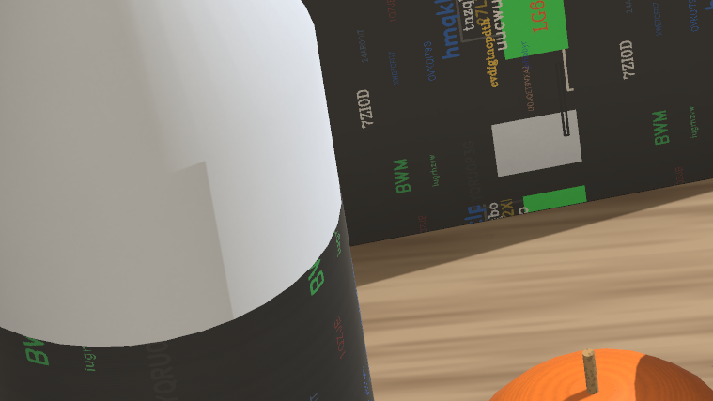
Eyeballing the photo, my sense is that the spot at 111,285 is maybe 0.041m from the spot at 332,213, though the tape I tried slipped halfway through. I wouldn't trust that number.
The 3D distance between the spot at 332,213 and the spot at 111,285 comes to 0.049m.
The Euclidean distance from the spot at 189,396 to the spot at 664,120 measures 0.278m.
